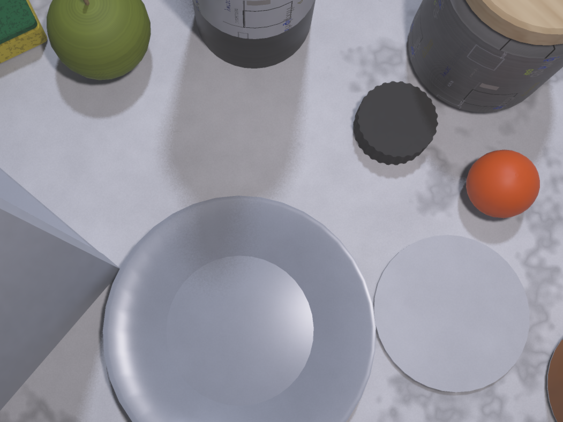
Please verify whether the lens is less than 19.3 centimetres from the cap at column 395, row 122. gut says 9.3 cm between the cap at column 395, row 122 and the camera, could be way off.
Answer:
no
